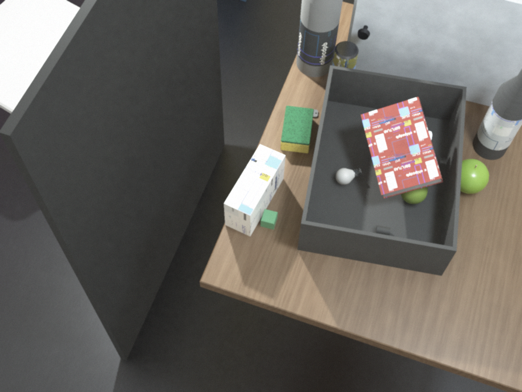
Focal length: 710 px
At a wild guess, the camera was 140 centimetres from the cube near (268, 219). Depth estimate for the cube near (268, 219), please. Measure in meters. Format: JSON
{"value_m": 1.48}
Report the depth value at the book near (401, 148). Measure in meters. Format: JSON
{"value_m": 1.45}
